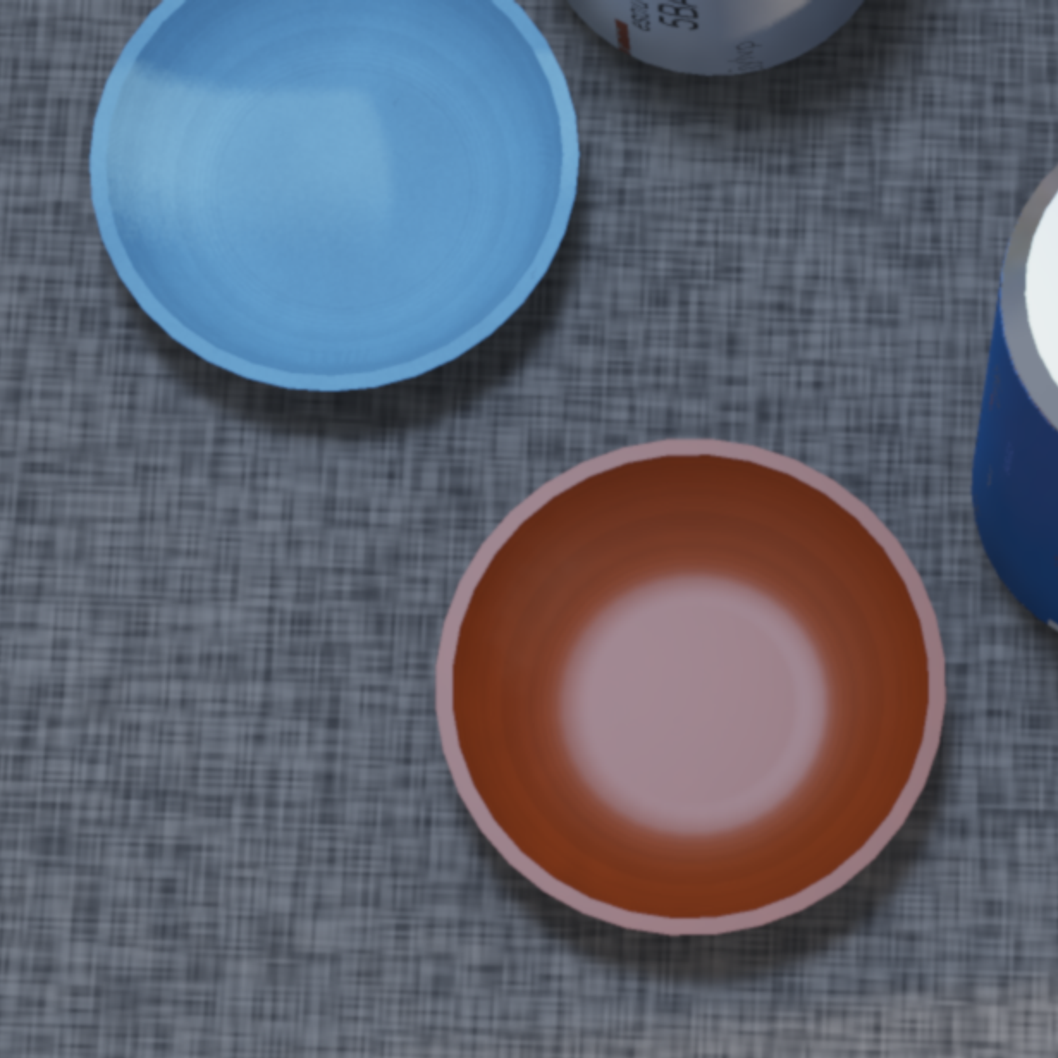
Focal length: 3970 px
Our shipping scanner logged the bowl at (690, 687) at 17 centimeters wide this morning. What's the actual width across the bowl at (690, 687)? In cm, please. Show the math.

True size ~ 17.0 cm (as stated)
There's nothing to calculate: the width is 17.0 cm.
